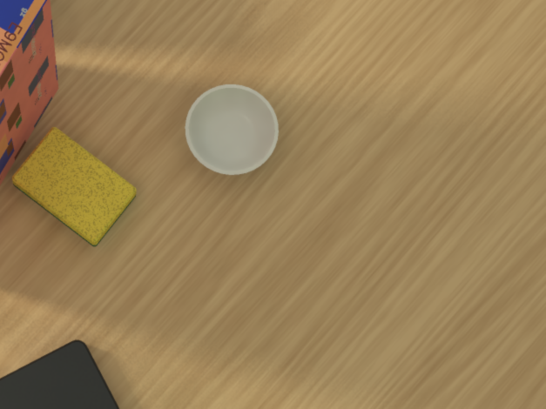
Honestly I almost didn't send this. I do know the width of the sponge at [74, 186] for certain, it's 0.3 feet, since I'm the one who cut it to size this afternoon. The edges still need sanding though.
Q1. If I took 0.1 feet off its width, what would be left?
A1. 0.2 feet

